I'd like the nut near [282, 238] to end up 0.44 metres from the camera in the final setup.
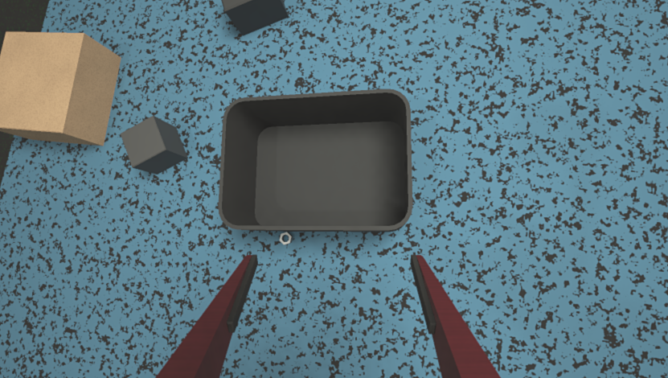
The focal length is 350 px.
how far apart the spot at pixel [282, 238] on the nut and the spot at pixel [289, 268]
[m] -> 0.026 m
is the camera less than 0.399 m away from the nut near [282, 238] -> Yes
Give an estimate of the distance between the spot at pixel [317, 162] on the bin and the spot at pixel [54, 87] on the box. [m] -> 0.246 m
